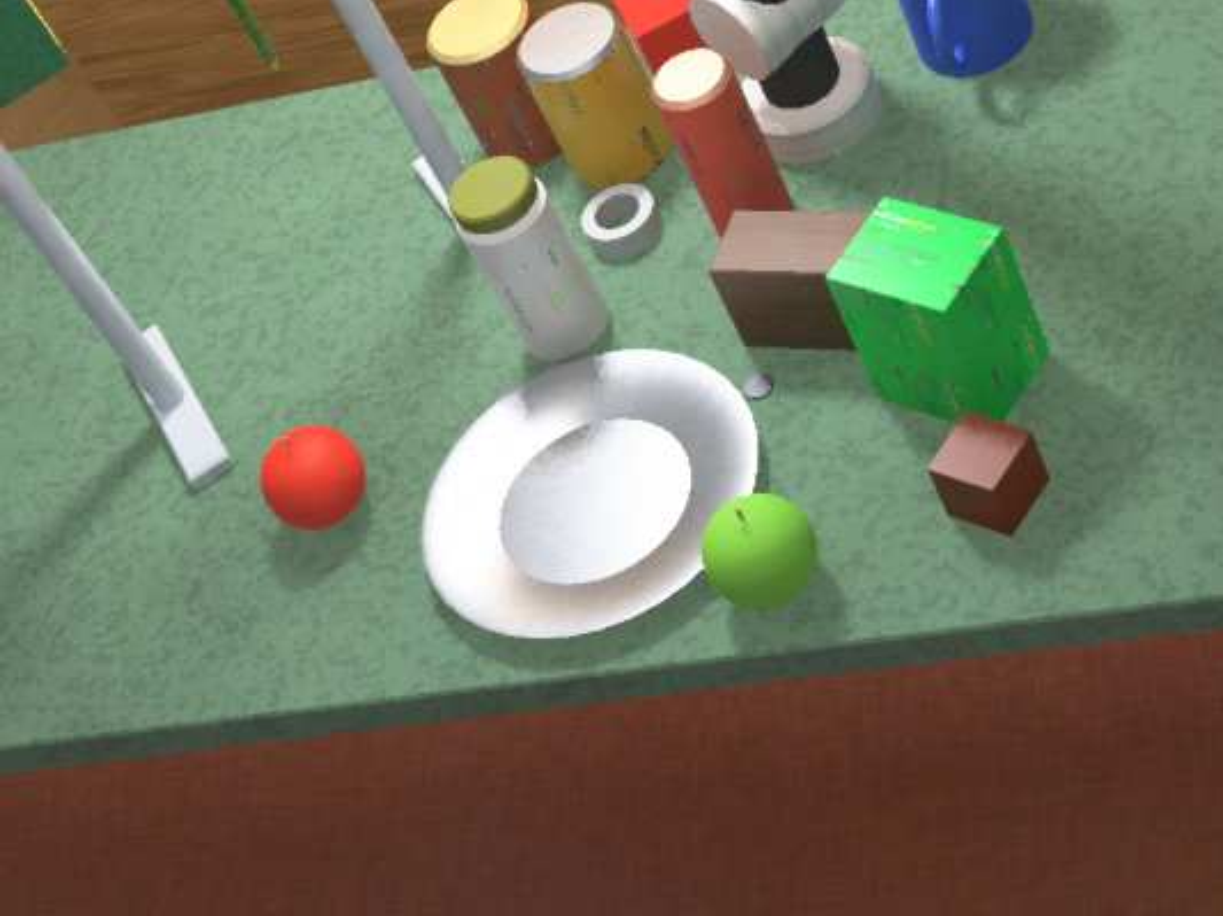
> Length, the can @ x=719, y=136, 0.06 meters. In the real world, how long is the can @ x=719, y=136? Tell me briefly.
It's 0.06 meters, as stated.
